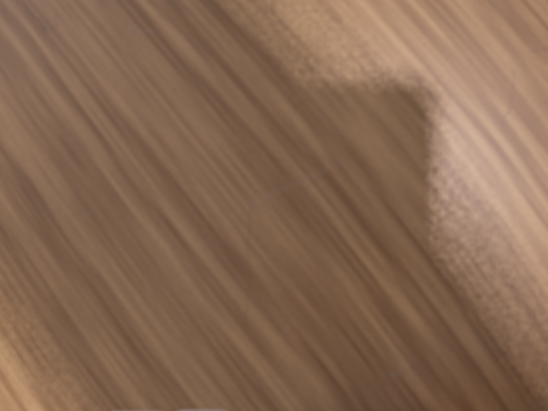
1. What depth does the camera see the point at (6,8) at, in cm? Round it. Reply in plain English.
Seen from the camera, the point at (6,8) lies at a depth of 12 centimetres.
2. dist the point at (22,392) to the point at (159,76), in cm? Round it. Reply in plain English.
In the real scene, the point at (22,392) and the point at (159,76) are separated by 8 centimetres, point to point.
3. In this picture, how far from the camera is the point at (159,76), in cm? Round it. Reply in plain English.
The point at (159,76) is at a depth of 11 centimetres.
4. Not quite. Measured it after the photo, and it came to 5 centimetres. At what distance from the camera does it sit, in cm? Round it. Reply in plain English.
Measured from the camera, the point at (159,76) is 5 centimetres away.
